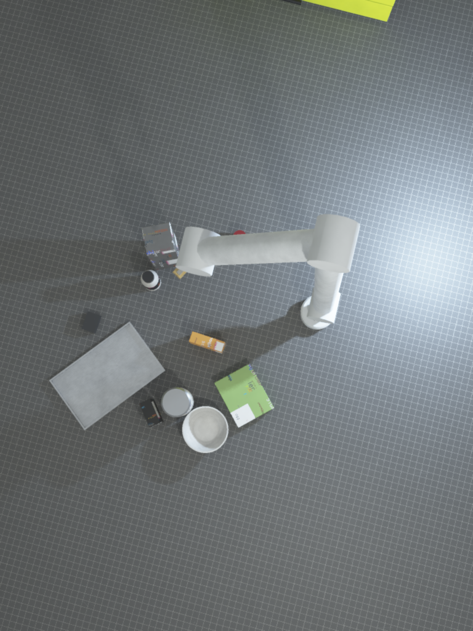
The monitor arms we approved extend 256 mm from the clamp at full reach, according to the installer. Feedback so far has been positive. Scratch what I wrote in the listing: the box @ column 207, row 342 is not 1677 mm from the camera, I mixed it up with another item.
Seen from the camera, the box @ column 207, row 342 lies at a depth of 1811 mm.
